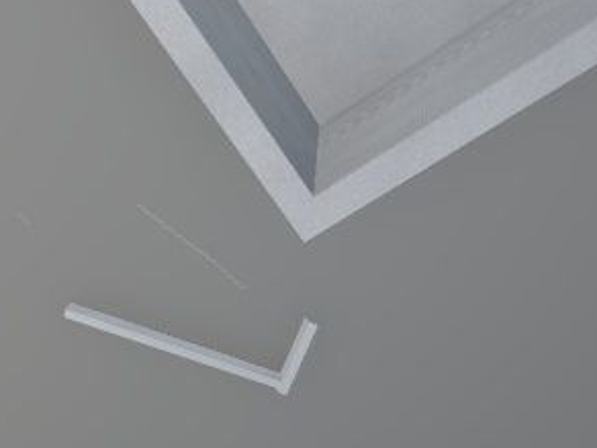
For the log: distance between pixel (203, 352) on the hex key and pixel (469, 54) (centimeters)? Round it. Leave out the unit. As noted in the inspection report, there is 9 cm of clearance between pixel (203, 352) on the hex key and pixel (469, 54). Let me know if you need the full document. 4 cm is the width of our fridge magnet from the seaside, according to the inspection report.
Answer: 9
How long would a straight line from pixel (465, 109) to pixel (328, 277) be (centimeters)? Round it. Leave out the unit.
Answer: 7
